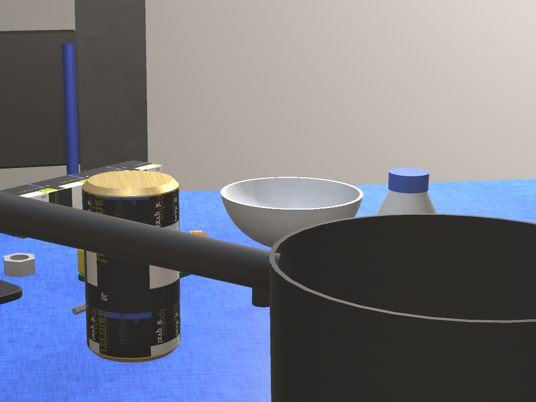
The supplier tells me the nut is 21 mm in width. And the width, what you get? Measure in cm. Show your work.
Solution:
Real size ≈ 2.1 cm (from the question)
No estimate is needed, so the answer is 2.1 cm.
